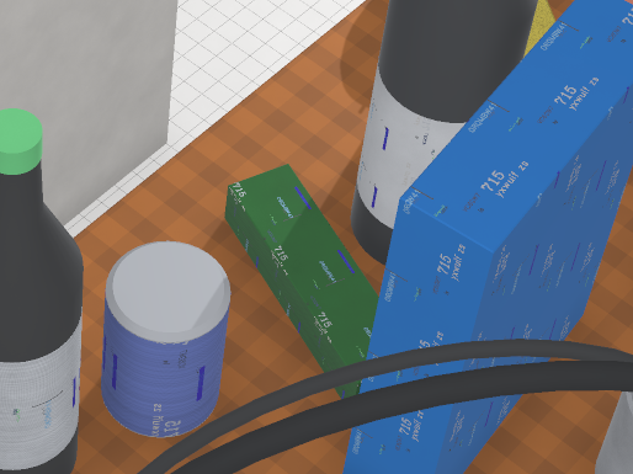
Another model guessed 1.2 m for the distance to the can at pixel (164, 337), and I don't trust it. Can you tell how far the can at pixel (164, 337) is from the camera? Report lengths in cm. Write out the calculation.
Real size ≈ 7.1 cm
Edges: (104, 336), (224, 342)
Size in the image = √((224 - 104)² + (342 - 336)²) = 120 px
Focal length ≈ 2130 px
Distance = focal length · real size / size in the image = 2130 · 7.1 / 120 = 126.0 cm
